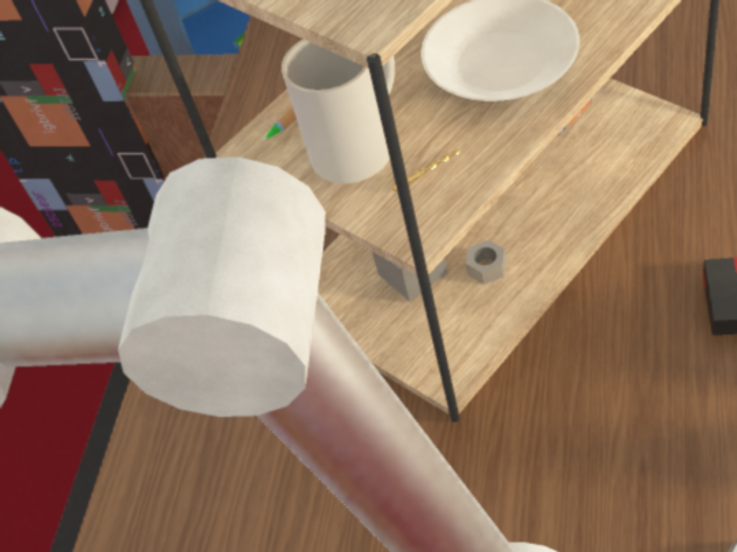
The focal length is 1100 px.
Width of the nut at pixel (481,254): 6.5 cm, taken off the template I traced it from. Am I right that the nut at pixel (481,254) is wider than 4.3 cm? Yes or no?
yes
